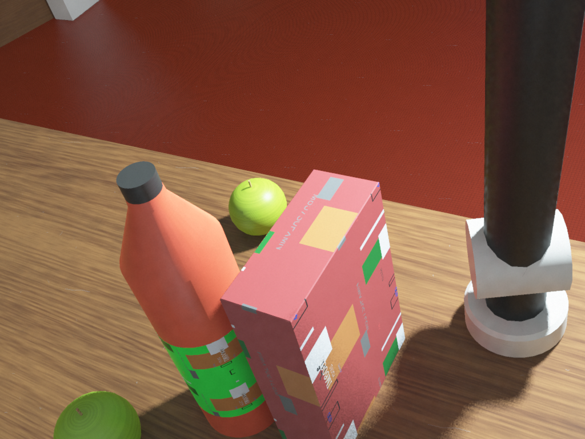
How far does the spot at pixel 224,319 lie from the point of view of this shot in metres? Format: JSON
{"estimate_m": 0.562}
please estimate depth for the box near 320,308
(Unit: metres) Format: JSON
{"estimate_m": 0.517}
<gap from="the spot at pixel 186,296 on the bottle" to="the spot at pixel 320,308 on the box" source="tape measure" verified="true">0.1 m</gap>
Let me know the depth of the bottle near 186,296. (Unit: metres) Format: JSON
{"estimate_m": 0.502}
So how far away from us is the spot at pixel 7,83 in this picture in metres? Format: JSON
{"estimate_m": 2.746}
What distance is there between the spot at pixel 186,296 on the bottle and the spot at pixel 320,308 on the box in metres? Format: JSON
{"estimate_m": 0.1}
